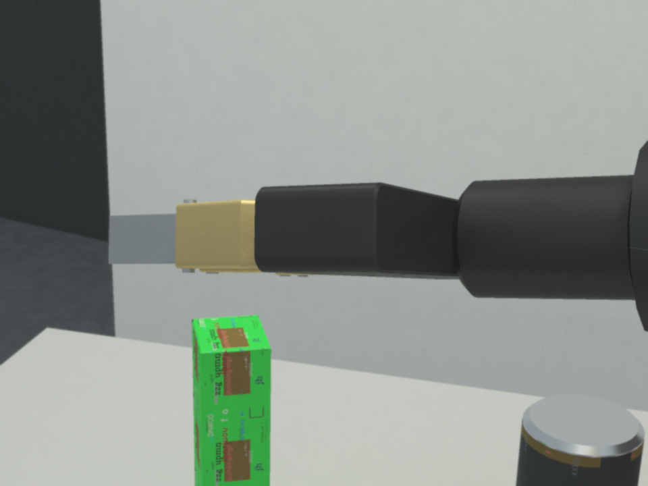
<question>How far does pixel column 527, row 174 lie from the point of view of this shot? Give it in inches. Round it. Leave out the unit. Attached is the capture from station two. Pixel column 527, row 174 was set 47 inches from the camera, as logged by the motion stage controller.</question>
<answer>47</answer>
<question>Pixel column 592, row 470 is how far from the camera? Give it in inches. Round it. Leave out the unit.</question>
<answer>29</answer>
